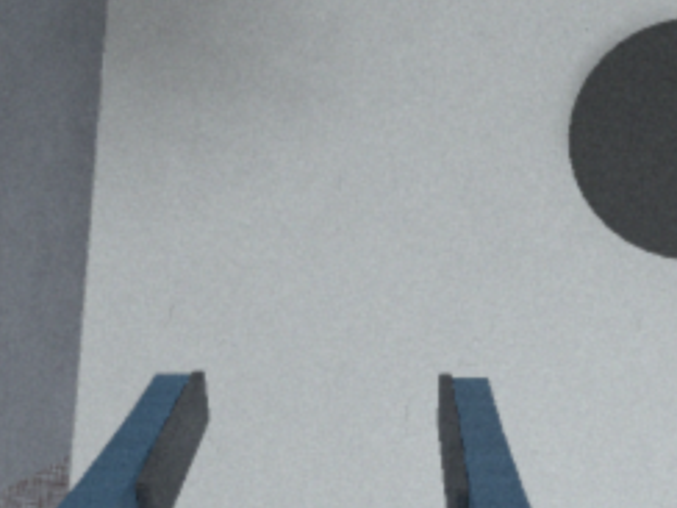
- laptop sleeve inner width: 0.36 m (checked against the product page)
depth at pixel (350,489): 0.295 m
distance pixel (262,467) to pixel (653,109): 0.224 m
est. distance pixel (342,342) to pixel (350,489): 0.062 m
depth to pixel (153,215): 0.309 m
